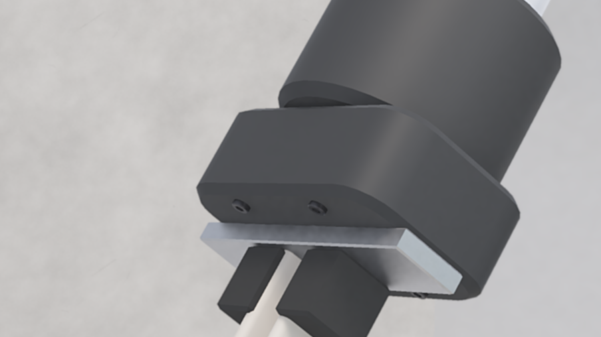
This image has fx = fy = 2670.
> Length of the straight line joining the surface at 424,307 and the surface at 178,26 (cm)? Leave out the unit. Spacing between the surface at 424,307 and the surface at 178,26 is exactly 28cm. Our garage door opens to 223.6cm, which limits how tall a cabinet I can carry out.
28
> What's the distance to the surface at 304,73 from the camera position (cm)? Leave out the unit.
52.8
